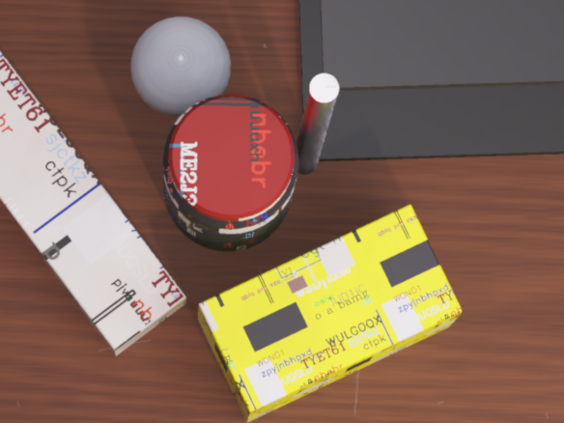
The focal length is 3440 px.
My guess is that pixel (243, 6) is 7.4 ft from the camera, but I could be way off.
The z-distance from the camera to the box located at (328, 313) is 6.2 ft.
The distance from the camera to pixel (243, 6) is 6.5 ft.
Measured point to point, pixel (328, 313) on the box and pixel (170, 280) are 0.3 ft apart.
